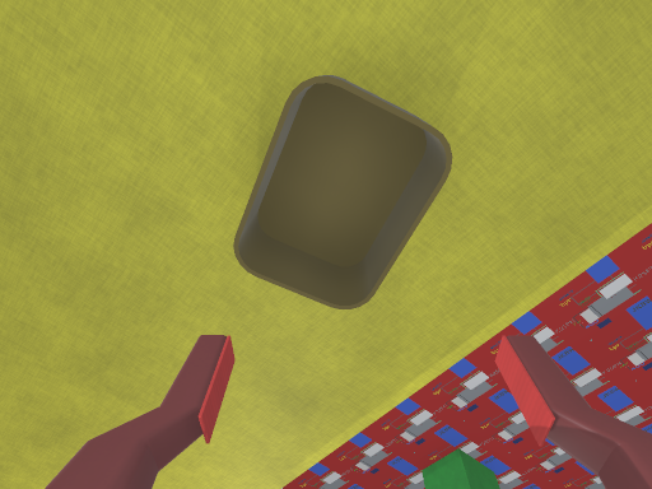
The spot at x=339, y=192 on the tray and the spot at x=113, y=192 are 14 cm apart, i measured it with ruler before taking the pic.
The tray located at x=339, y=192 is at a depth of 21 cm.
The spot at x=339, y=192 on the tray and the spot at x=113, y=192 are 14 cm apart.
